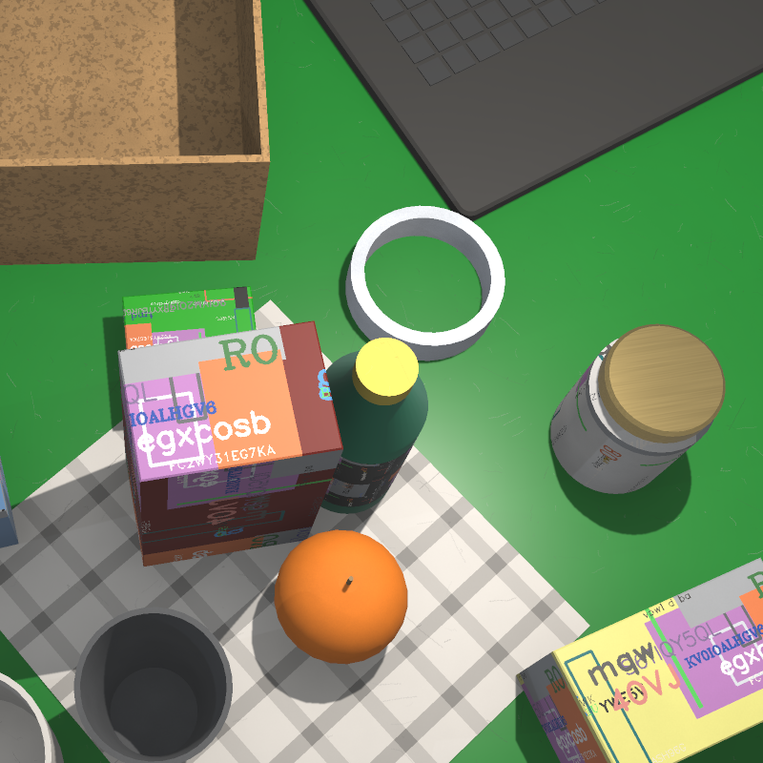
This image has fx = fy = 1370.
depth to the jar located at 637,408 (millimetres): 707
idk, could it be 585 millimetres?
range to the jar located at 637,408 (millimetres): 707
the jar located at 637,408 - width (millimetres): 66
